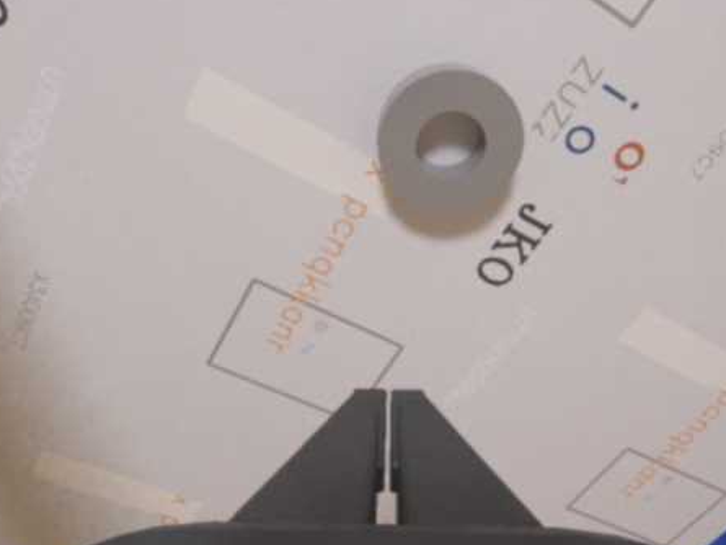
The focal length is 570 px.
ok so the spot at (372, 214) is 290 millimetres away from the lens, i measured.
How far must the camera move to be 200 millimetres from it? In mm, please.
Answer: 90 millimetres
